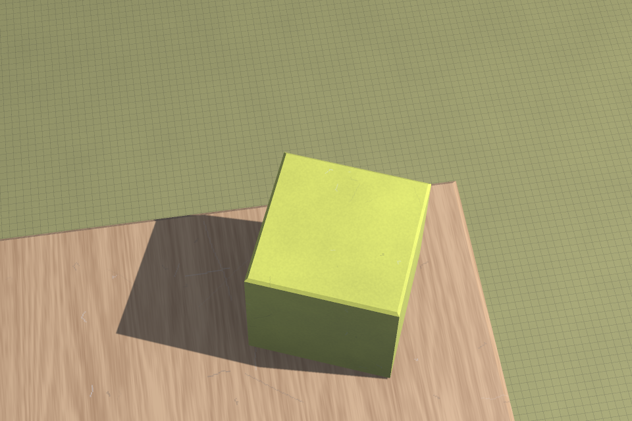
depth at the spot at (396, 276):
44.4 centimeters
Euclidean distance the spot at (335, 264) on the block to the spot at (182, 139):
108.4 centimeters
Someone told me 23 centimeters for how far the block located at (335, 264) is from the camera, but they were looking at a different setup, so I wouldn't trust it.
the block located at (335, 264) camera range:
44.6 centimeters
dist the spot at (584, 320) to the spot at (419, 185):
98.4 centimeters
